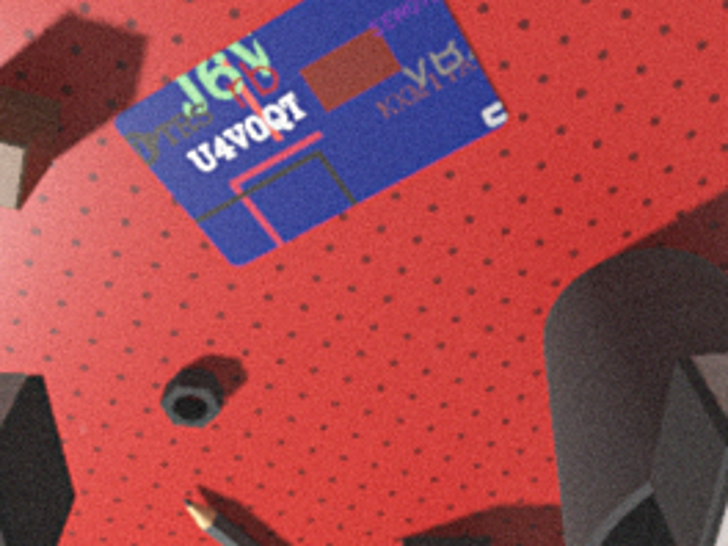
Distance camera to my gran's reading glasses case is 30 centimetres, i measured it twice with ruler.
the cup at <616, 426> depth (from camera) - 17 centimetres
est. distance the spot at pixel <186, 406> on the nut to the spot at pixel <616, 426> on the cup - 13 centimetres
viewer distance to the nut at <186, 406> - 25 centimetres
